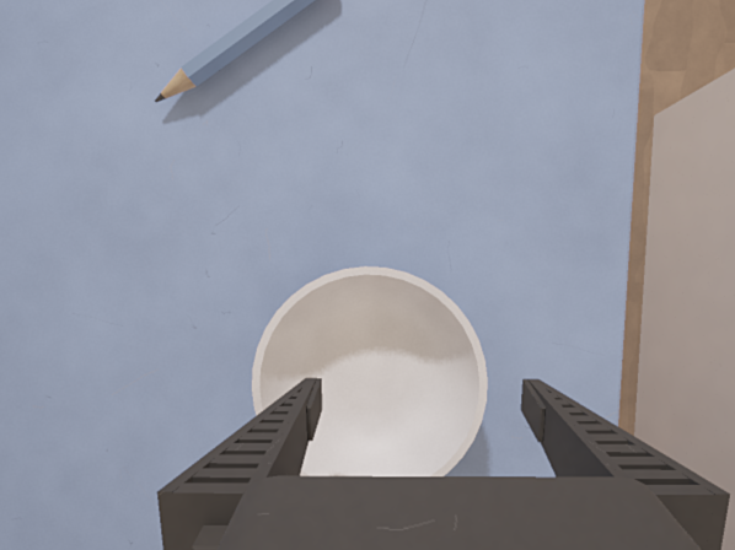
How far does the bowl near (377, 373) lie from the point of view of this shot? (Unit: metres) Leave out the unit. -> 0.199
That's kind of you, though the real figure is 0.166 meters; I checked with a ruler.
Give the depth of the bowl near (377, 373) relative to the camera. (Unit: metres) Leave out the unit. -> 0.166
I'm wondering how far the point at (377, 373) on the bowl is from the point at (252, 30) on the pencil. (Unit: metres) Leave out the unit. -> 0.129
